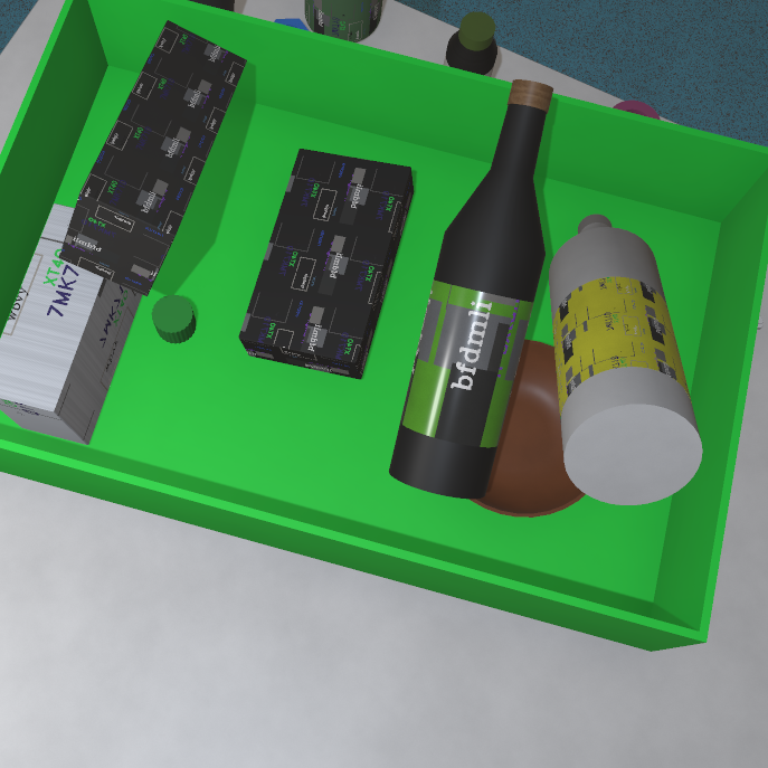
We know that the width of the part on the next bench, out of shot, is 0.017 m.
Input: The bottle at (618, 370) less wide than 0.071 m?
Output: no
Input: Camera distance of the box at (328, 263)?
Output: 0.851 m
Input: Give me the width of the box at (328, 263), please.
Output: 0.107 m
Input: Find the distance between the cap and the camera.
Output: 0.855 m
